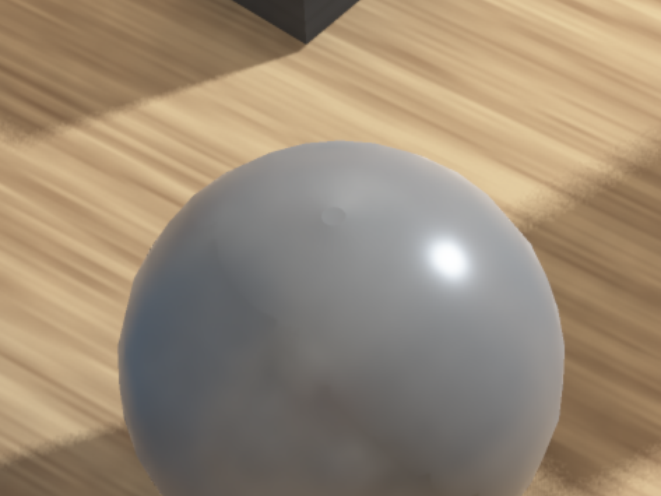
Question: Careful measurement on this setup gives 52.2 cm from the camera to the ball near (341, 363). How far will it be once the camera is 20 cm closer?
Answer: 32.2 cm

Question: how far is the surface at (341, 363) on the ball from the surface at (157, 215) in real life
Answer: about 14.1 cm

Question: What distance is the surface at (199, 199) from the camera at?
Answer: about 55.5 cm

